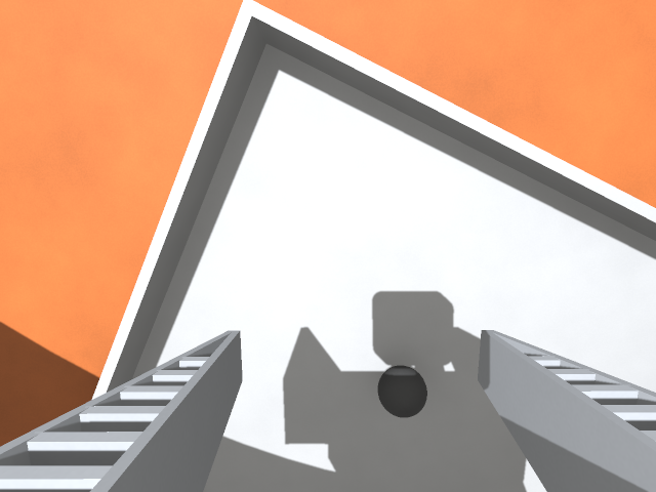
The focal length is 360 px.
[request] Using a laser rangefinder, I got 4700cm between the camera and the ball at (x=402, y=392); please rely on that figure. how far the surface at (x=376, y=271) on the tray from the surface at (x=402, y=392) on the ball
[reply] Approx. 6.1cm.
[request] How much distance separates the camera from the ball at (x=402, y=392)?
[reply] 4700cm can't be right. It looks like about 17.6cm.
